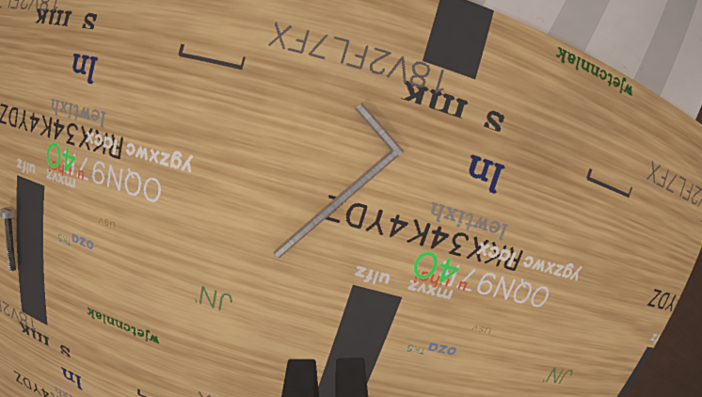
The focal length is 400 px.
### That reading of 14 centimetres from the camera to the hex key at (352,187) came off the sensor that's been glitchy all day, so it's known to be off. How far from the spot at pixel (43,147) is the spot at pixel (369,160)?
16.1 centimetres

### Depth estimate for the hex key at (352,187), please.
15.6 centimetres

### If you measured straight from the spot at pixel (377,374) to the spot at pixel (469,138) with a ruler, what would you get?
11.9 centimetres

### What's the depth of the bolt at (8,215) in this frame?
15.6 centimetres

